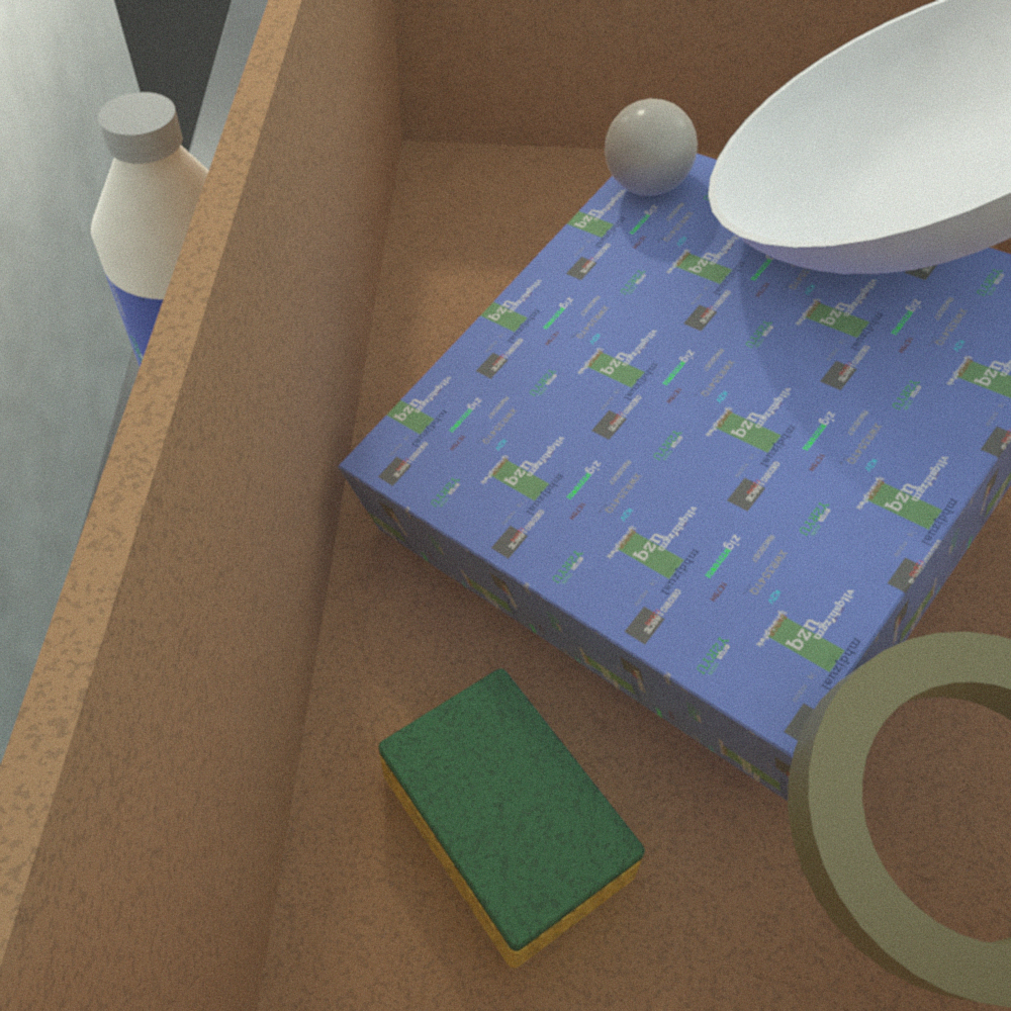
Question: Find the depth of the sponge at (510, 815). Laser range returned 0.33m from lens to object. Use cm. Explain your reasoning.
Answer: Depth = 33.0 cm, as given
No estimate is needed, so the answer is 33.0 cm.
